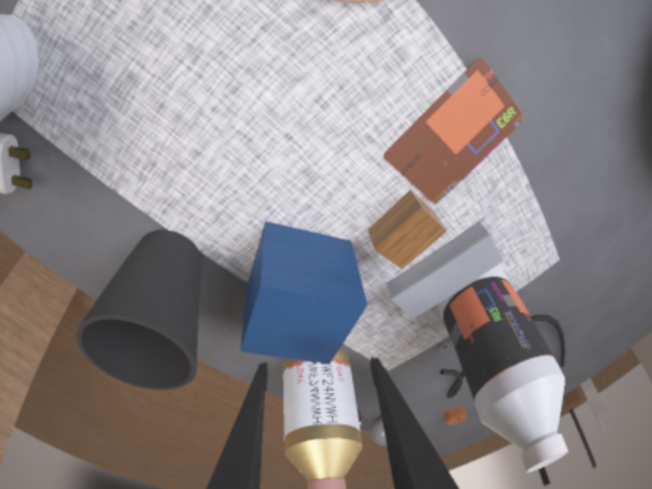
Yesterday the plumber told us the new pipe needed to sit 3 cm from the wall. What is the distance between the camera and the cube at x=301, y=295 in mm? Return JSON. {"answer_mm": 178}
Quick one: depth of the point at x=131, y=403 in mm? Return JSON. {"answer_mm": 1865}
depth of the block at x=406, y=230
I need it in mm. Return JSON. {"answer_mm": 206}
